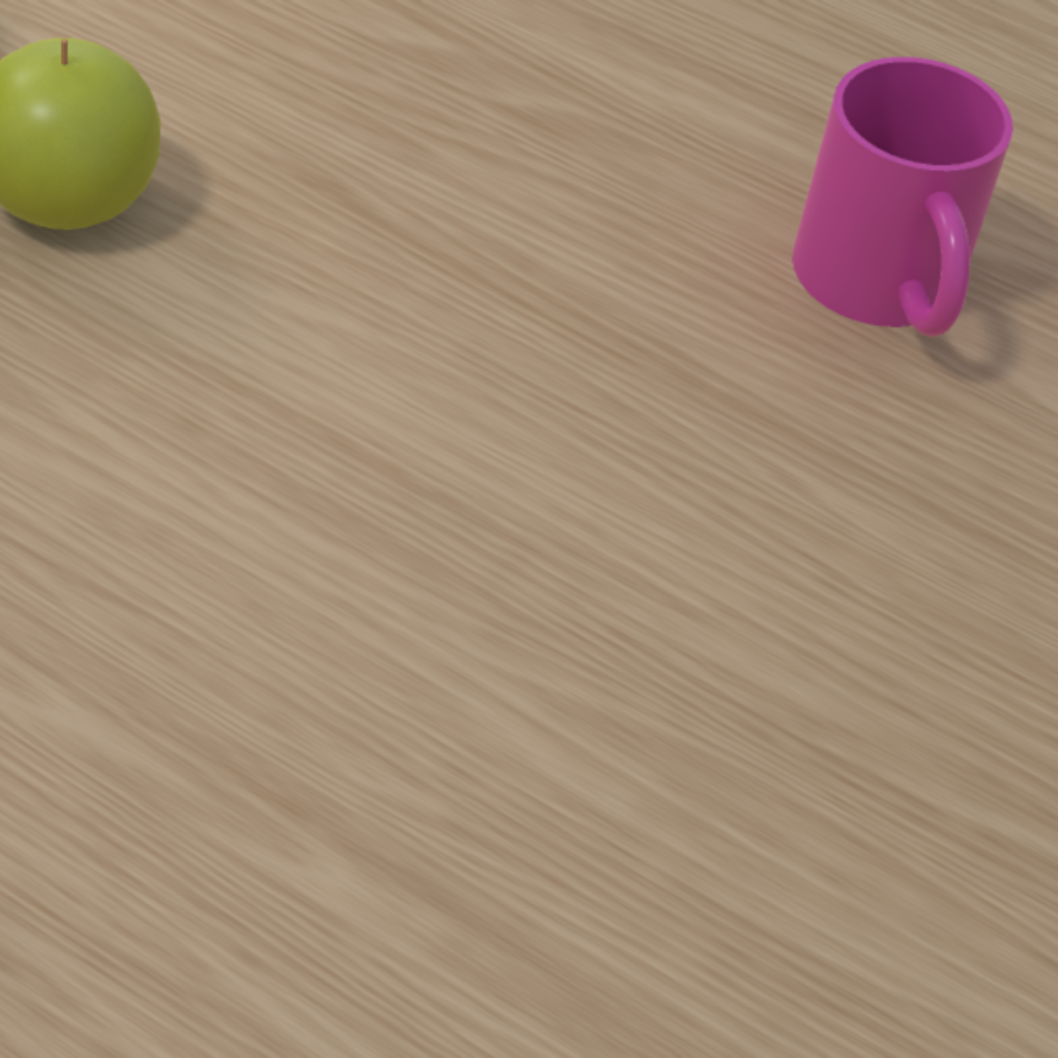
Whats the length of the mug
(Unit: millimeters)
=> 100
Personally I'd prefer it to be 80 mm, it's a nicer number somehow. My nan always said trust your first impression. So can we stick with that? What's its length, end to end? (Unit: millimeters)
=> 100
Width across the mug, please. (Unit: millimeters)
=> 64
